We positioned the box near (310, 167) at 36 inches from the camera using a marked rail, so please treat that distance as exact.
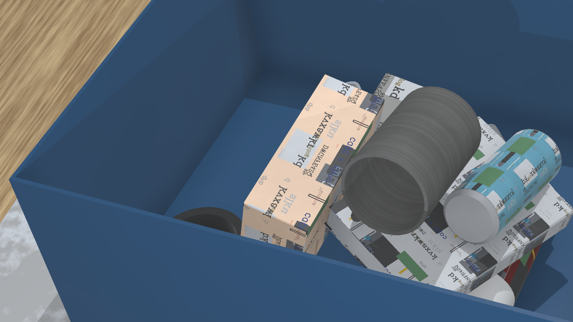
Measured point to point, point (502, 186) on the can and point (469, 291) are 2.8 inches apart.
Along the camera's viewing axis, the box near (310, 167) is 36 inches out.
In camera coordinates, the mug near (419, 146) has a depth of 33.3 inches.
